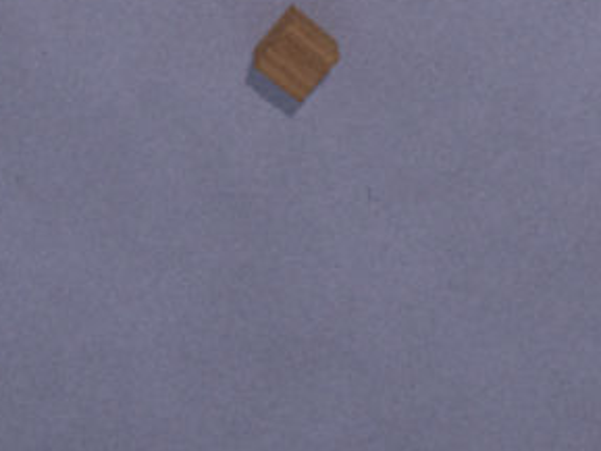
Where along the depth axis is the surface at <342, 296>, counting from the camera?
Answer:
394 millimetres
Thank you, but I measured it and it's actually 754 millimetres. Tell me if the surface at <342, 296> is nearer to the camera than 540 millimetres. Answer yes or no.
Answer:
No
